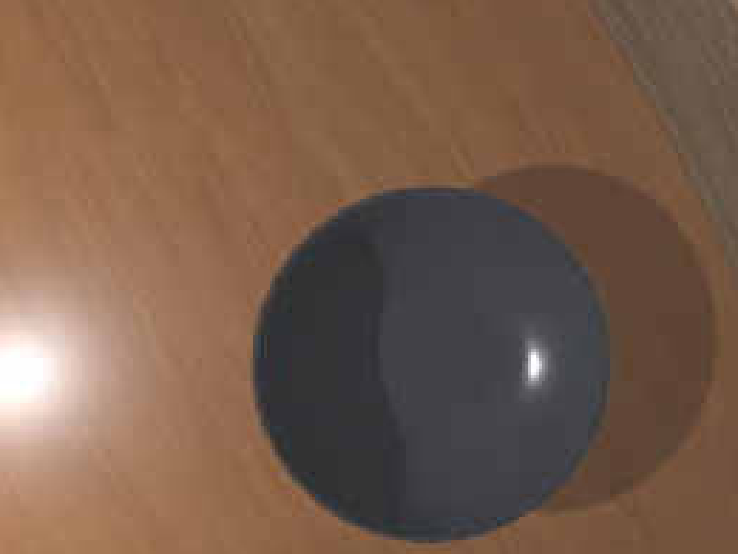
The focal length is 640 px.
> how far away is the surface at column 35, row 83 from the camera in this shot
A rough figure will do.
About 37 cm
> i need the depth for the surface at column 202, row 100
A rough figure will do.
About 37 cm
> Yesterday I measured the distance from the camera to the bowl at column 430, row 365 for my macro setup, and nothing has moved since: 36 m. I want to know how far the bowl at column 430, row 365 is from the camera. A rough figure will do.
About 36 cm, going by the photo. Is 36 m a typo?
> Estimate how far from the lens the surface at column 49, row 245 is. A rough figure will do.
About 37 cm
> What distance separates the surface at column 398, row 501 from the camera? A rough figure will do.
About 33 cm
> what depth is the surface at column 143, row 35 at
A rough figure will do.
About 37 cm
